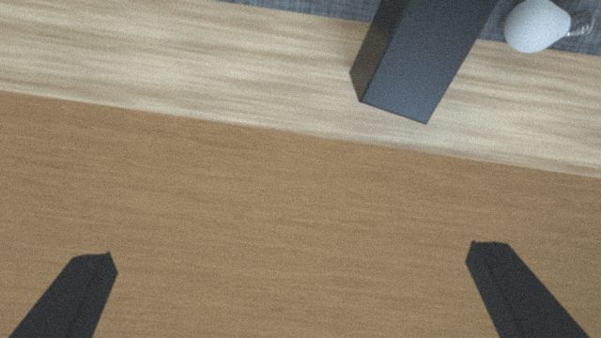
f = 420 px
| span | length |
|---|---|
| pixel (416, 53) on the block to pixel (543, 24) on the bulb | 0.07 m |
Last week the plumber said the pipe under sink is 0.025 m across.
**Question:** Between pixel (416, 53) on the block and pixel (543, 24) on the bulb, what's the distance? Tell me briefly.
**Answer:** It comes to 0.07 m.

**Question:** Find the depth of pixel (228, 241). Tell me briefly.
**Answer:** It's 1.46 m away.

